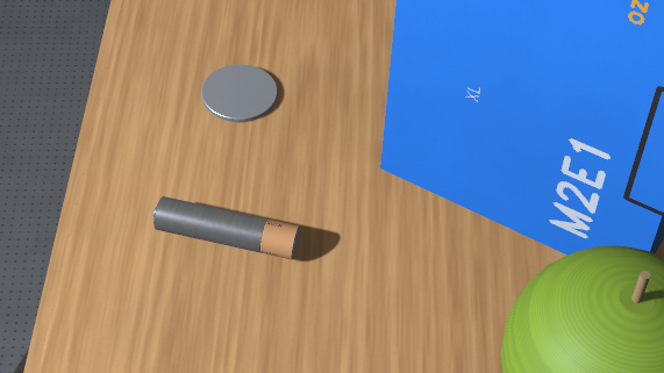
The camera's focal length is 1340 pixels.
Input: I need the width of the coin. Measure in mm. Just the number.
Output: 25
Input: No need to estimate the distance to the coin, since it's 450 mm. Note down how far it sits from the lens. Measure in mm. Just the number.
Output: 450
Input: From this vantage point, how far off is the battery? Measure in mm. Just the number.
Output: 401
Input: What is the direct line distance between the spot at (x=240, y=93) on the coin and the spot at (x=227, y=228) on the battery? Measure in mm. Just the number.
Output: 63
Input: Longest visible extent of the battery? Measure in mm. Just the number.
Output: 45
